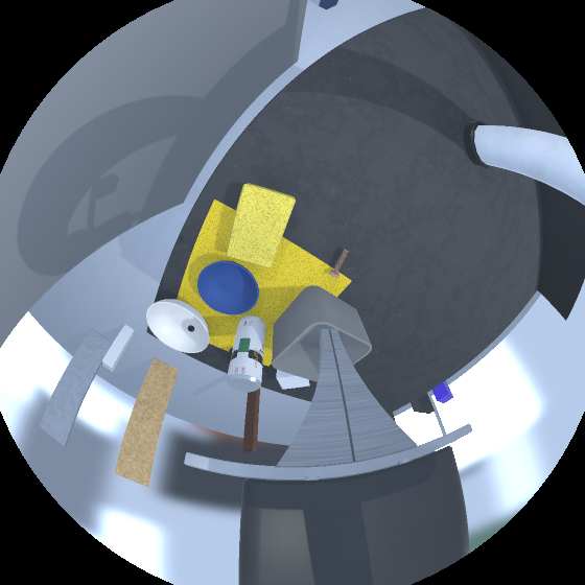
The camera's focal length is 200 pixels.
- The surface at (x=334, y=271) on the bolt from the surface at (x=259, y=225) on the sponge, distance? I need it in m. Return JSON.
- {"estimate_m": 0.136}
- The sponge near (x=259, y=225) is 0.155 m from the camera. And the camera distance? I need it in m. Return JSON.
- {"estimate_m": 0.155}
